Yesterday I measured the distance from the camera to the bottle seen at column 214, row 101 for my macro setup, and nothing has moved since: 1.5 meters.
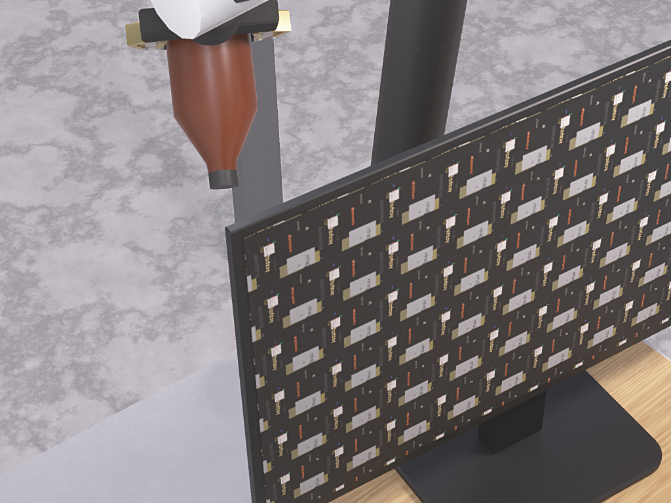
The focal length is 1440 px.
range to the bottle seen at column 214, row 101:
1.5 meters.
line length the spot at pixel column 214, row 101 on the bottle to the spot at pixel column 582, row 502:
0.55 meters.
